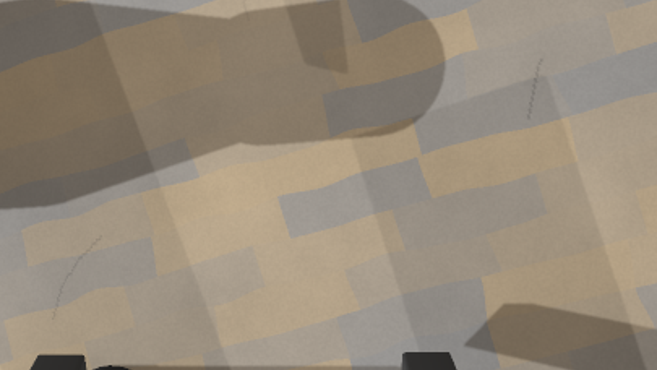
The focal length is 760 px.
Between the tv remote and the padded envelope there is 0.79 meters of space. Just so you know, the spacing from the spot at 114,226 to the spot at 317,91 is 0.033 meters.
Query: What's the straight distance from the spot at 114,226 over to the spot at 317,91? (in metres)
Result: 0.033 meters
